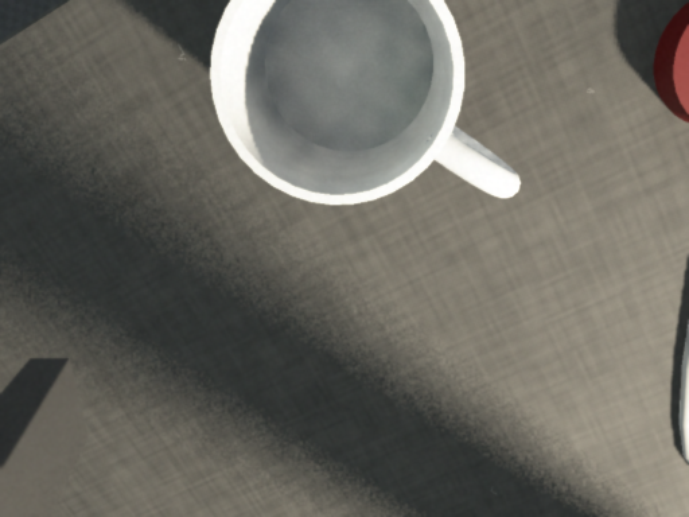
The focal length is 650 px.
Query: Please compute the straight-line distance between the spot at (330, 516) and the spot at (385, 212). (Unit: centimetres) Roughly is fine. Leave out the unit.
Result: 17
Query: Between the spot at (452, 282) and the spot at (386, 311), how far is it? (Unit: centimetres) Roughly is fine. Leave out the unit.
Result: 3
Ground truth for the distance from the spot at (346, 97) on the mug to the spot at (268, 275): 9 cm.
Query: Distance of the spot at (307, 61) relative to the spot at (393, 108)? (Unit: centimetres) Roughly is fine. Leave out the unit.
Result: 4
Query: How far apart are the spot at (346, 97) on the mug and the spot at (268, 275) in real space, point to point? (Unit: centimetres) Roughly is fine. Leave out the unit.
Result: 9
